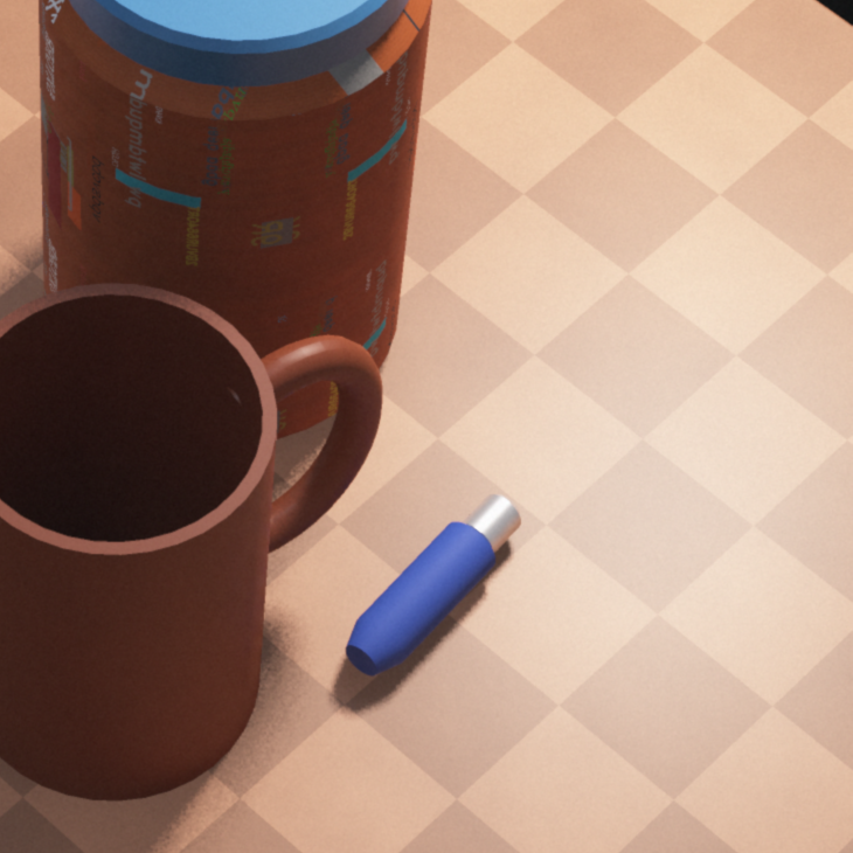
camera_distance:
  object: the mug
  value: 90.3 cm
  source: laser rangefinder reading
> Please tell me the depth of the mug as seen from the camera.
The stated value is 90.3 cm.
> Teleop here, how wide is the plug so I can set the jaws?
1.4 cm wide.
